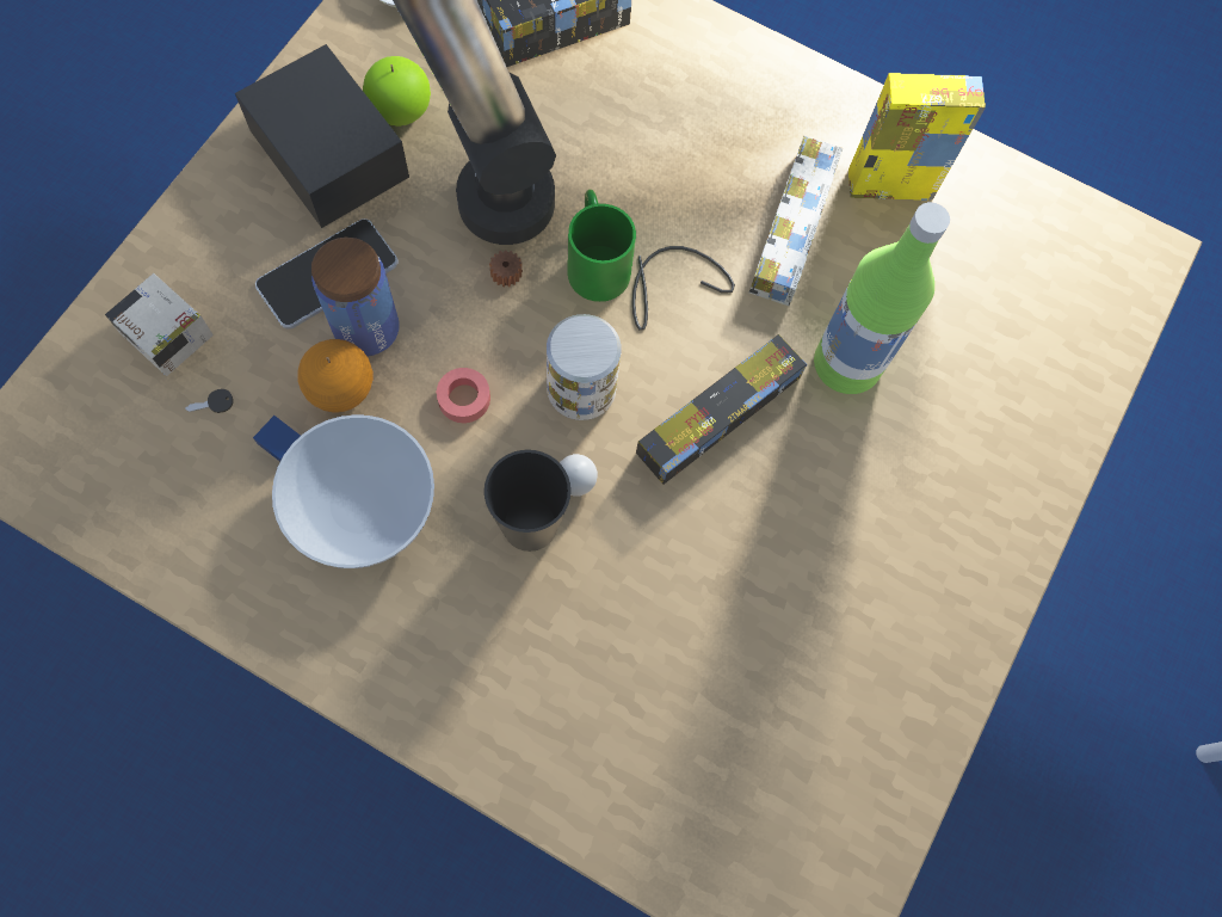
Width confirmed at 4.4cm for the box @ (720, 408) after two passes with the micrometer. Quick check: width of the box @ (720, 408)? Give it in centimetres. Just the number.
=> 4.4
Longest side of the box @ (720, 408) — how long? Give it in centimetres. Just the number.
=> 17.7
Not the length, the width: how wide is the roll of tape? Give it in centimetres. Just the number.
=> 4.8
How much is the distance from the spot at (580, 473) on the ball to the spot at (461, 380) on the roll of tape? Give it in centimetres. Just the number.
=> 15
